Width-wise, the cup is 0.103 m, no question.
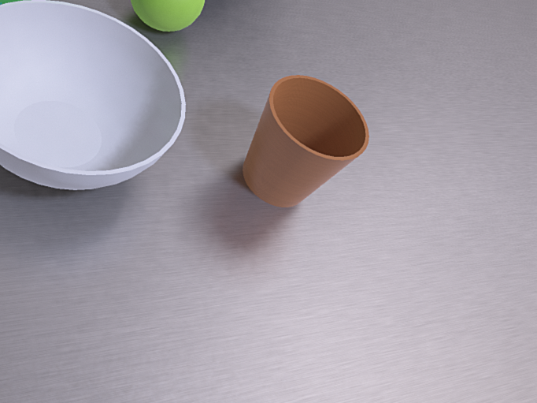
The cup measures 0.103 m across.
